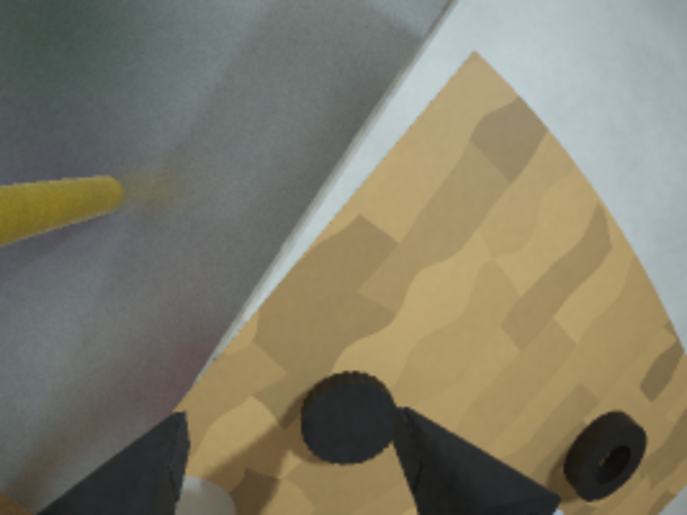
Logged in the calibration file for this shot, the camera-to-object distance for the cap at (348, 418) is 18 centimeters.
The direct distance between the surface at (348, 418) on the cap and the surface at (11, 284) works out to 98.6 centimeters.
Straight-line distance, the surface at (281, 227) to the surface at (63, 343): 58.4 centimeters.
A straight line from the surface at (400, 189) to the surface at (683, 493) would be 36.3 centimeters long.
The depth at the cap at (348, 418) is 18 centimeters.
